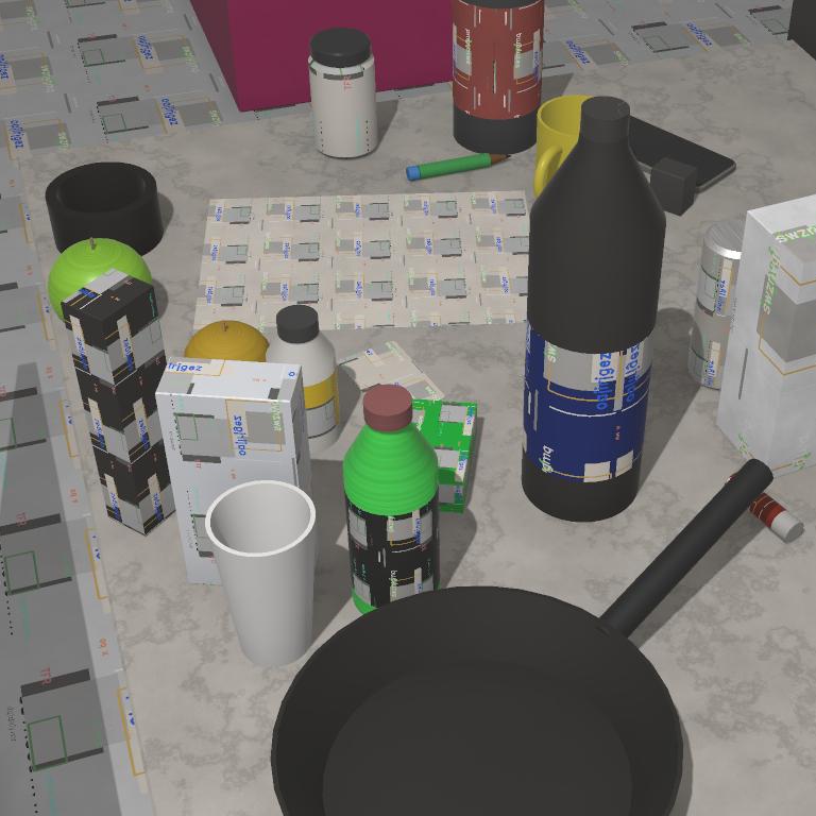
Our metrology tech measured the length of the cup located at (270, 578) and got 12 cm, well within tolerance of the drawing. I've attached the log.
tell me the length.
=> 12 cm.
